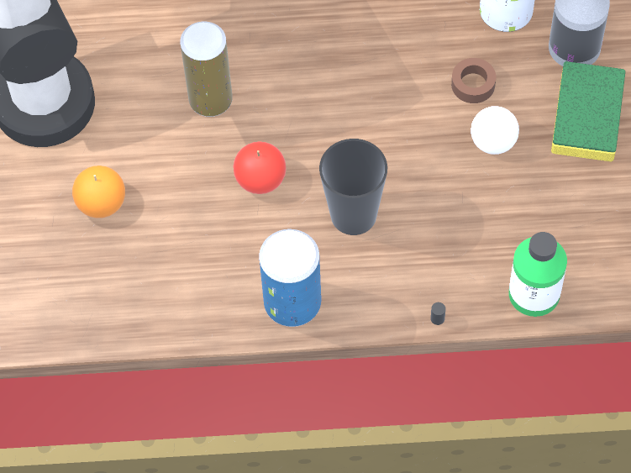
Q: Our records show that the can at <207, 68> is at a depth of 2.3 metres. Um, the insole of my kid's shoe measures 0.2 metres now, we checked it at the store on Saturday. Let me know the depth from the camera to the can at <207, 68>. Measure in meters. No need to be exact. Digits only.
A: 2.3
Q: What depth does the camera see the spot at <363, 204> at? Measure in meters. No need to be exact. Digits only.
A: 2.2
